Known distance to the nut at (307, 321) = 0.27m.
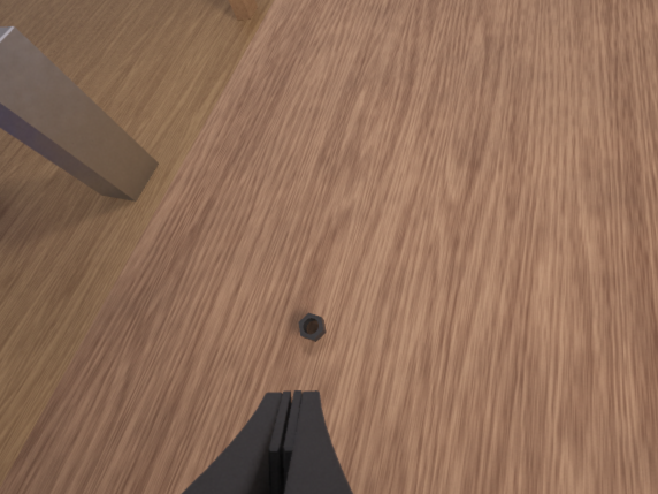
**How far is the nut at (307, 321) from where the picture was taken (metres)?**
0.27m

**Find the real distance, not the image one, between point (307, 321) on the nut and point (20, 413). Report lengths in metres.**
1.421m

